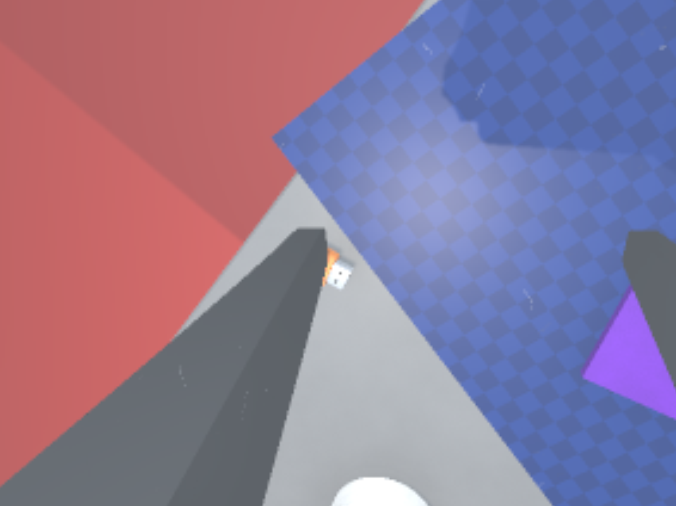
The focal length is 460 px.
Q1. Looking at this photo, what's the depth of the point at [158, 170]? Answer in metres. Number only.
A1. 1.154

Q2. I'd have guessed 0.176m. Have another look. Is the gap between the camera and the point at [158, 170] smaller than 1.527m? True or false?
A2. True

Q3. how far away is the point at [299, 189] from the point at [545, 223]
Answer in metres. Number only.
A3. 0.135

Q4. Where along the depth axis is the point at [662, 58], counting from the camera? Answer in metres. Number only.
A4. 0.176

